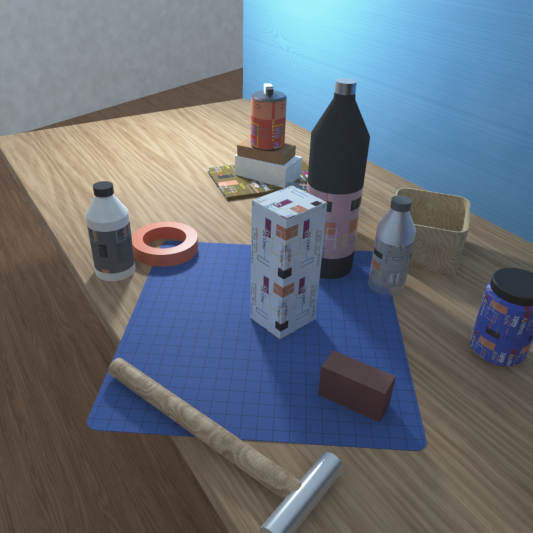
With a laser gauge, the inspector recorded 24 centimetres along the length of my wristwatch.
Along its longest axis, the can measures 11.2 centimetres.
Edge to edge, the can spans 7.1 centimetres.
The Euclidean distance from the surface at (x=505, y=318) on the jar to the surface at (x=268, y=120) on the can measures 63.4 centimetres.
